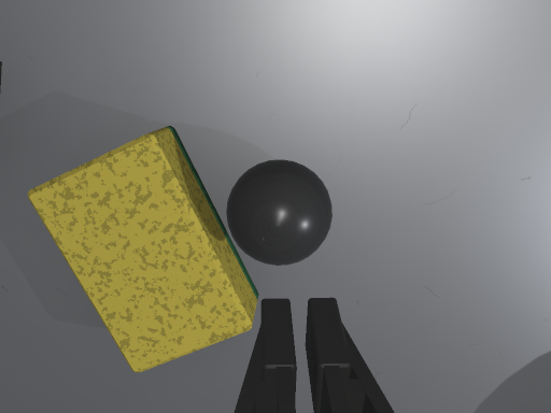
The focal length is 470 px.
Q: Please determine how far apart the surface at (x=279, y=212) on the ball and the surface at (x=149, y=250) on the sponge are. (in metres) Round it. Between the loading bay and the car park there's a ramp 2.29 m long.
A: About 0.06 m
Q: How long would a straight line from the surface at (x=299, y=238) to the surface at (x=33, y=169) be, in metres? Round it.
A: About 0.14 m
